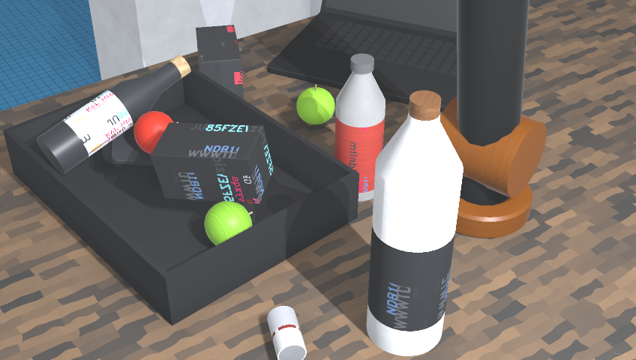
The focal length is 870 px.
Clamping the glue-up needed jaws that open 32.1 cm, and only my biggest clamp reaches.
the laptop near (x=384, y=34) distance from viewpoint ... 158.2 cm
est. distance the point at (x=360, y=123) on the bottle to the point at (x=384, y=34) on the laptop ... 49.6 cm
